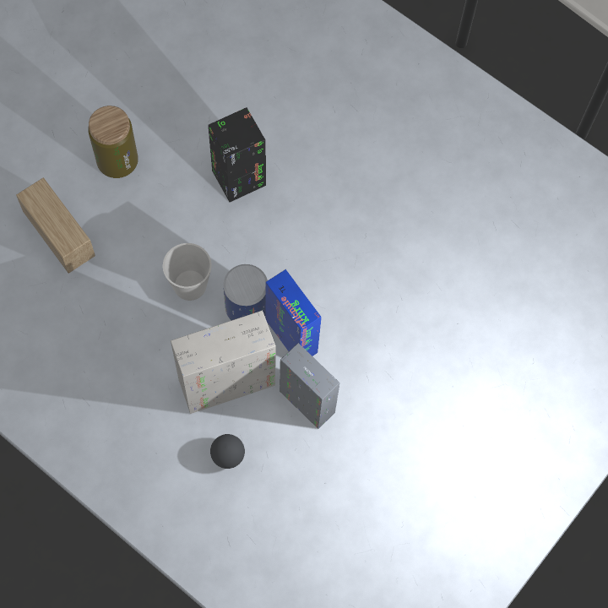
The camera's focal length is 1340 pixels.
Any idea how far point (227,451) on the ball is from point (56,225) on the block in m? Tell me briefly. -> Around 0.49 meters.
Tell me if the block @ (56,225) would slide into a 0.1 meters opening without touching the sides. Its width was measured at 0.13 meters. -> No
